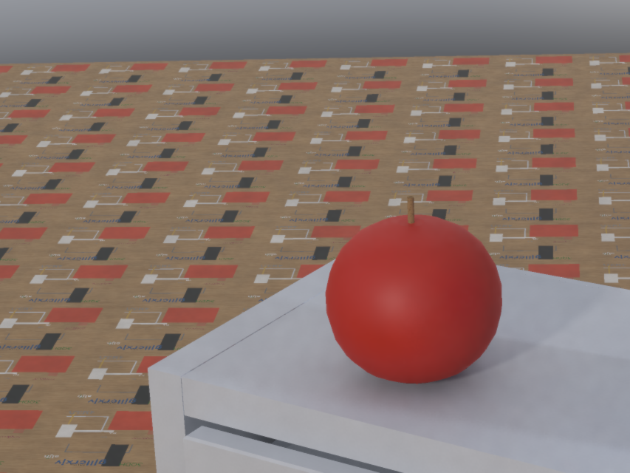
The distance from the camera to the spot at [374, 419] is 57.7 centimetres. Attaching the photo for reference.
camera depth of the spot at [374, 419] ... 57.7 centimetres.
